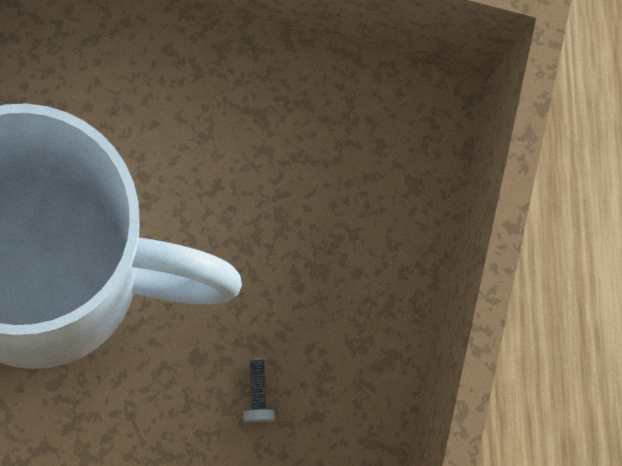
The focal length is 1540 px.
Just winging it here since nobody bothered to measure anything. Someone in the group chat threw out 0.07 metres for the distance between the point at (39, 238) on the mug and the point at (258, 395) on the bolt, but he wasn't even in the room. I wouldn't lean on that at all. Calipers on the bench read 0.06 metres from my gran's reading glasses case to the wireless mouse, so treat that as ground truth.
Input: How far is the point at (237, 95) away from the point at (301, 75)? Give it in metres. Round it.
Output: 0.03 metres
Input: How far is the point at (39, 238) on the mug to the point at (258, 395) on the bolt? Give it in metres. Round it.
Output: 0.1 metres
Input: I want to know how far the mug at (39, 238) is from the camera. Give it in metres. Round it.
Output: 0.57 metres
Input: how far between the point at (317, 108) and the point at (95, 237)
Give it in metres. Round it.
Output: 0.1 metres
